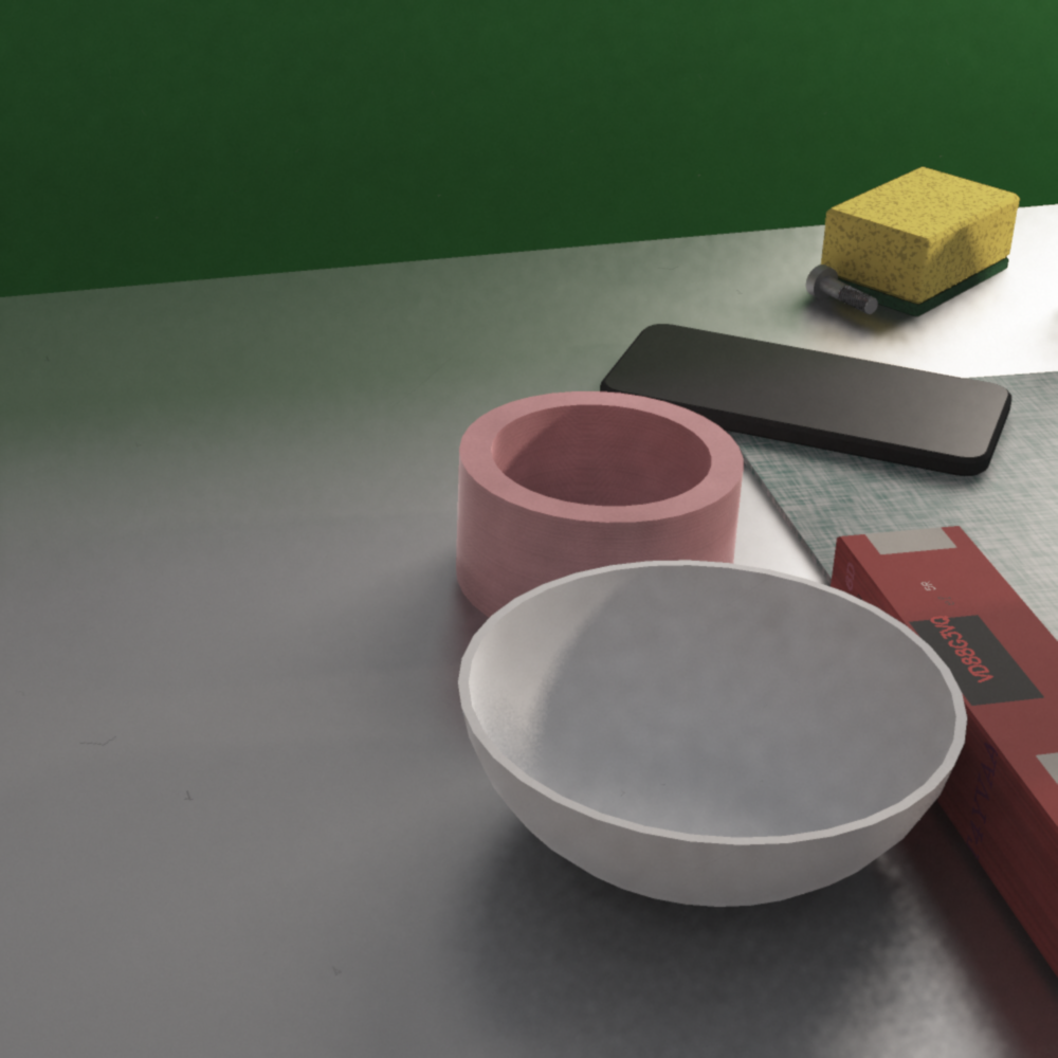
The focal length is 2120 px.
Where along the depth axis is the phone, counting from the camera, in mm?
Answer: 860mm
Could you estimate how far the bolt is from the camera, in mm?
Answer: 968mm
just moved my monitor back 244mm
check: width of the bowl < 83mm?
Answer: no
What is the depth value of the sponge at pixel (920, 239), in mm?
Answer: 948mm
